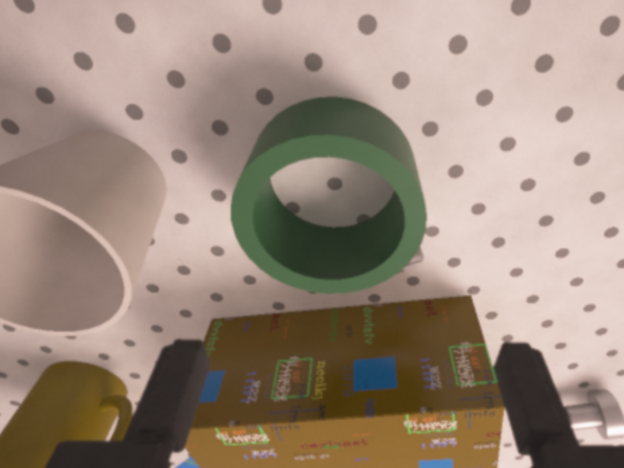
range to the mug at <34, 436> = 13.2 in
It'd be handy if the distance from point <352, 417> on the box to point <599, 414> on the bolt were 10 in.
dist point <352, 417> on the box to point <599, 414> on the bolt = 9.5 in
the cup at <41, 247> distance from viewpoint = 9.7 in
